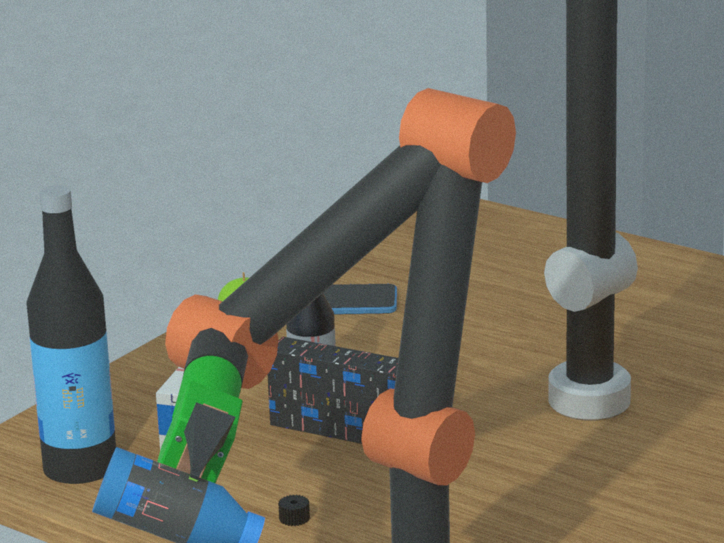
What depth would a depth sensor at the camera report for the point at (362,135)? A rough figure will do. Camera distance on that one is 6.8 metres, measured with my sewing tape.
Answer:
6.8 metres
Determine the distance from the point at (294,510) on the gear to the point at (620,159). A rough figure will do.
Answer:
2.7 metres
